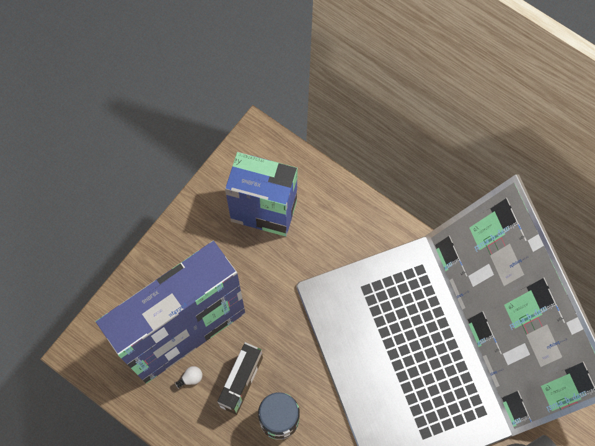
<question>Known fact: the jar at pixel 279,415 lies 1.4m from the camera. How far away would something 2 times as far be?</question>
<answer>2.8m</answer>
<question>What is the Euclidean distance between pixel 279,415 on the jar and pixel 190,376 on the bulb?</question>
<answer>0.18m</answer>
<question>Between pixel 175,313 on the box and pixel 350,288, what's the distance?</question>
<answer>0.37m</answer>
